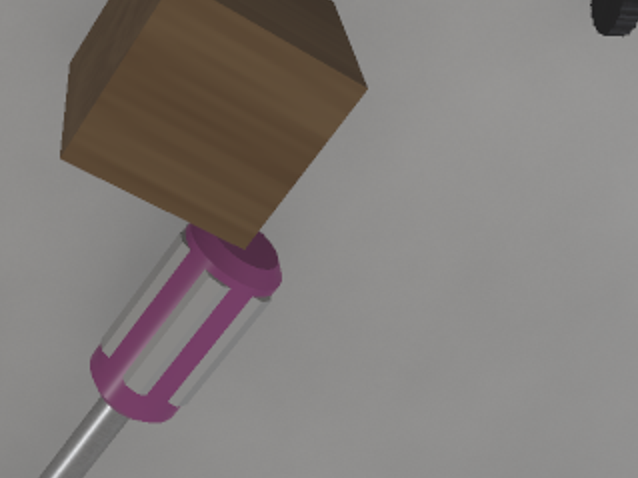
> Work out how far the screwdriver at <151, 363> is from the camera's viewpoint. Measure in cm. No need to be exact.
23
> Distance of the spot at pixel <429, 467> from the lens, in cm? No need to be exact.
29
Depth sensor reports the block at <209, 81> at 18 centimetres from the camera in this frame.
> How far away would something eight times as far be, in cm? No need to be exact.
144
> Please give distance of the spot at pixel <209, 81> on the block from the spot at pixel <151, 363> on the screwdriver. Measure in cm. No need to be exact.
7
